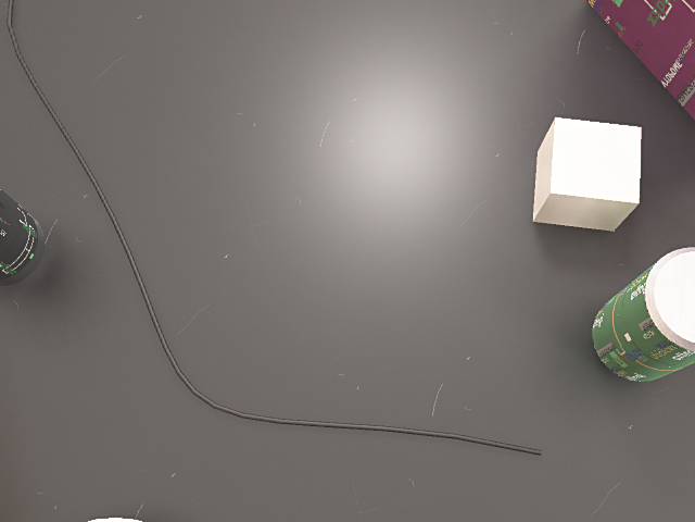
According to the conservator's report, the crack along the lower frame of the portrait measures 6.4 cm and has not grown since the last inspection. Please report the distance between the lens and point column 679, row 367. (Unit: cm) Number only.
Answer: 52.3
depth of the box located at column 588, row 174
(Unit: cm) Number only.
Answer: 57
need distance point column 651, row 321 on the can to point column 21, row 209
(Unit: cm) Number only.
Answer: 44.5
